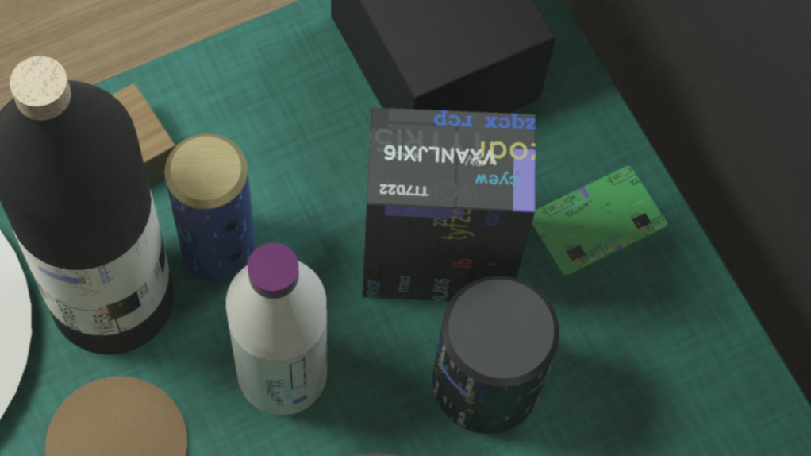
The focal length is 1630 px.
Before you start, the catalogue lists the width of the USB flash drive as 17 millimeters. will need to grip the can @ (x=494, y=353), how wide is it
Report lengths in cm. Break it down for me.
Distance ≈ 101.5 cm
Edge pixels: (438, 343), (549, 366)
Size in the image = √((549 − 438)² + (366 − 343)²) = 113 px
Real size = distance × size in the image ÷ focal length = 101.5 × 113 ÷ 1630 = 7.0 cm
